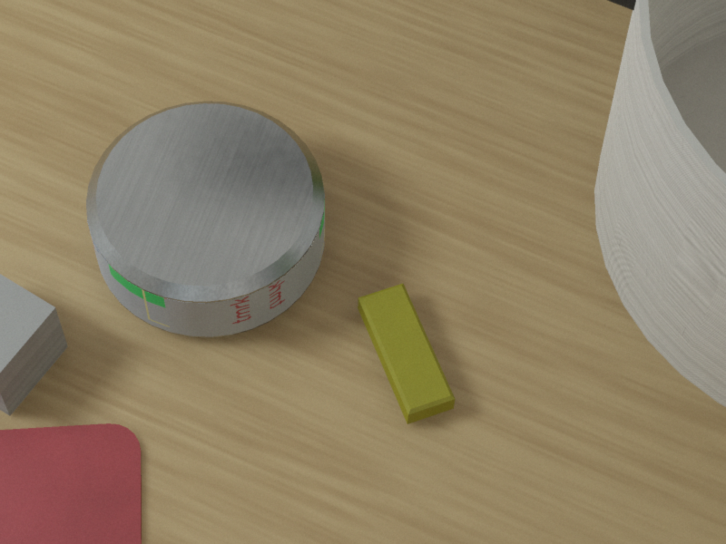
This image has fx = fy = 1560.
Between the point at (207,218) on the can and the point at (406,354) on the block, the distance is 8.5 cm.
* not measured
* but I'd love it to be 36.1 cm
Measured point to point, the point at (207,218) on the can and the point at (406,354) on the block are 8.5 cm apart.
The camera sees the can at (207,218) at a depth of 54.6 cm.
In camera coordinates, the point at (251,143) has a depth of 56.3 cm.
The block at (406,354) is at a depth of 54.9 cm.
